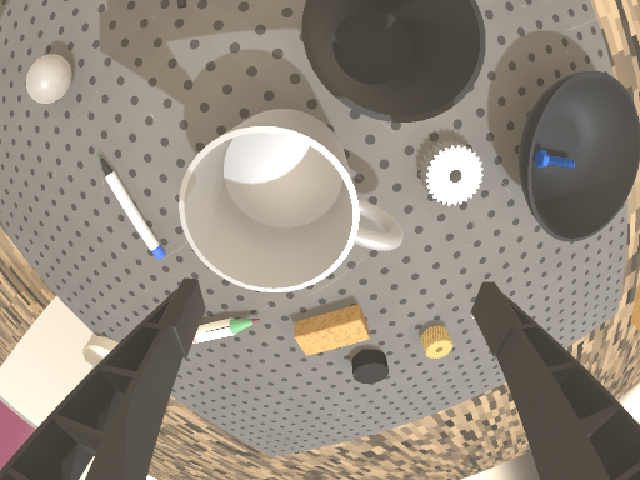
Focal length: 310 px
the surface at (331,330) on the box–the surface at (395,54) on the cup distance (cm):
22.3
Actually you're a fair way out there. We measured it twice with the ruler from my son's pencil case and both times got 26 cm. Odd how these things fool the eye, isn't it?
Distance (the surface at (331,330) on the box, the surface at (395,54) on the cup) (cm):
26
